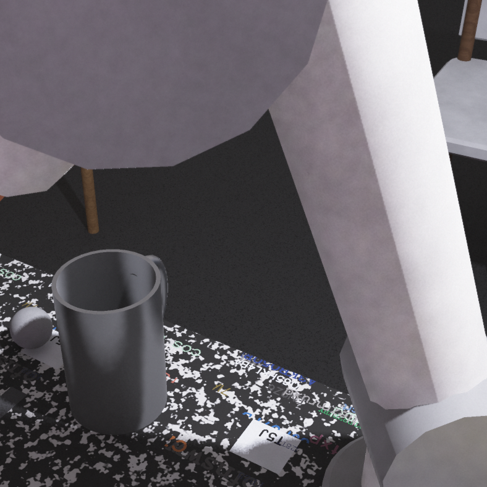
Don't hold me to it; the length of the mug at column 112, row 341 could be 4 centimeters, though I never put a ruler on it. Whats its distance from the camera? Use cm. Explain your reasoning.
Physical span: about 12.5 cm
Edge pixels: (109, 249), (109, 434)
Apparent span = 434 - 249 = 185 px
Focal length: about 750 px
Depth = focal length * physical span / apparent span = 750 * 12.5 / 185 = 50.7 cm
